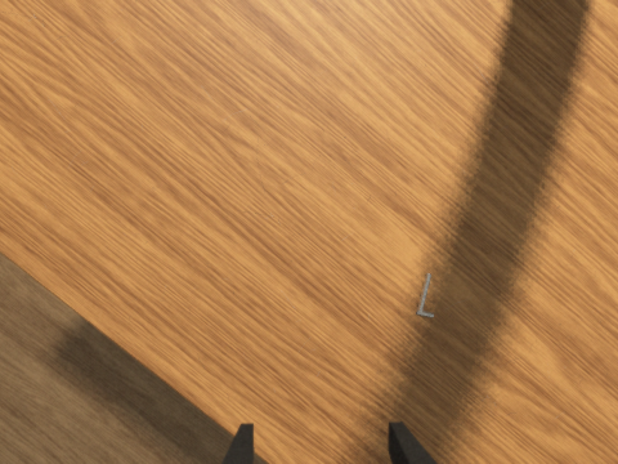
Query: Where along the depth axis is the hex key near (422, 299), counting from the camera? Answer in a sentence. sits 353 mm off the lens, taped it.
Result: The distance between the lens and the hex key near (422, 299) is 353 mm.
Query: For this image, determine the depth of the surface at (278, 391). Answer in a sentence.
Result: Relative to the camera, the surface at (278, 391) sits at a depth of 357 mm.
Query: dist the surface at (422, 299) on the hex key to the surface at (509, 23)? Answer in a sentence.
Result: The direct distance between the surface at (422, 299) on the hex key and the surface at (509, 23) works out to 184 mm.
